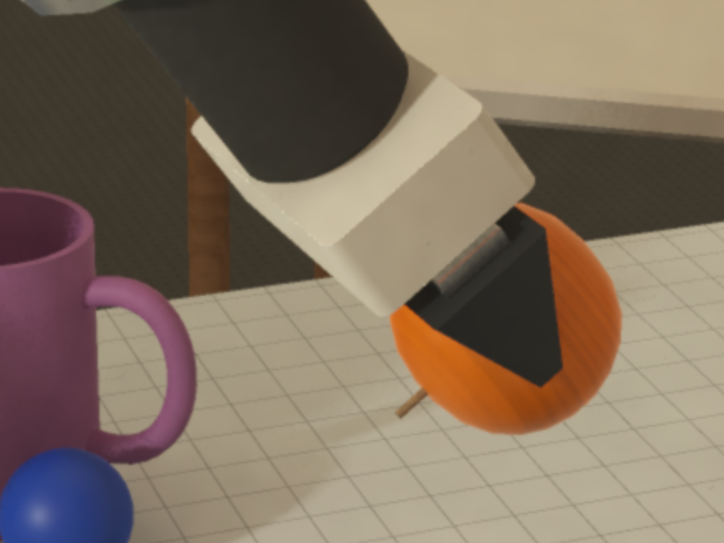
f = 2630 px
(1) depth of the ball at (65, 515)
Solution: 81.4cm
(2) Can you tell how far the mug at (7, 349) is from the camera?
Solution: 83.4cm
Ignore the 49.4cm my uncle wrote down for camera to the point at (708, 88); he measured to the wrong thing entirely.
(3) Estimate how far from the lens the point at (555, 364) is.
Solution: 68.3cm
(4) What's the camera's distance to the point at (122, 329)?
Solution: 100.9cm
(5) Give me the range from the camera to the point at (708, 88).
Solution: 167.8cm
